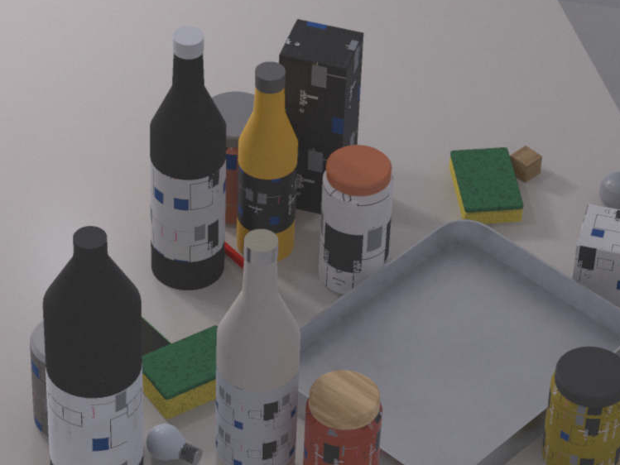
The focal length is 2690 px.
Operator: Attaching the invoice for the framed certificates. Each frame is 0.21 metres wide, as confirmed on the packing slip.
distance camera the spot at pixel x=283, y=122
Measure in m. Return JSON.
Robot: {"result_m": 2.68}
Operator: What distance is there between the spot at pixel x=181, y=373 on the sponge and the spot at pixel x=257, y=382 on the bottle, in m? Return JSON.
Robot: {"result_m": 0.2}
